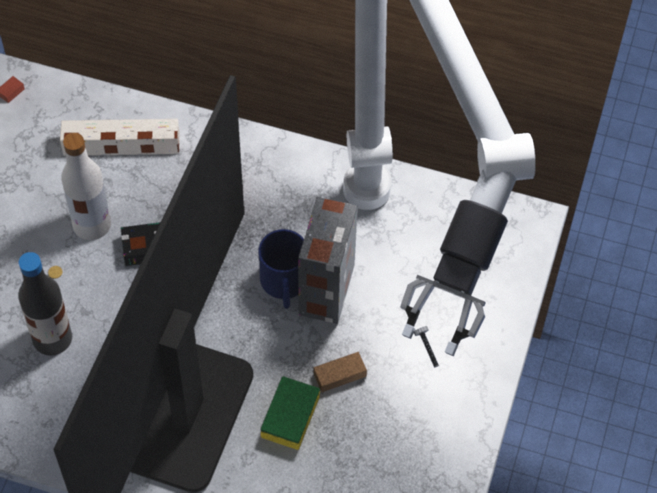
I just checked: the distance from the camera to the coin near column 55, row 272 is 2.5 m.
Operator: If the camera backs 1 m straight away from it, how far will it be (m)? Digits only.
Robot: 3.5
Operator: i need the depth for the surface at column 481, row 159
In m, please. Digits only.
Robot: 2.05
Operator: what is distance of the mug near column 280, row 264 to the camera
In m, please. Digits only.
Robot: 2.51
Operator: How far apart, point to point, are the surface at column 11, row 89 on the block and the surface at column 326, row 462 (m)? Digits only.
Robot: 0.82
